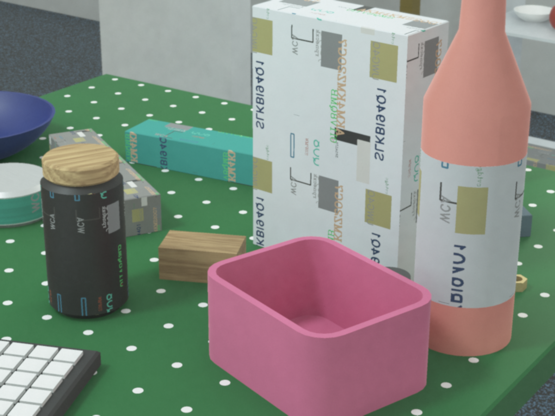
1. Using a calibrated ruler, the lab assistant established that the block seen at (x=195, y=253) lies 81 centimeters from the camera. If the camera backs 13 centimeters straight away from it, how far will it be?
That would be 94 centimeters.
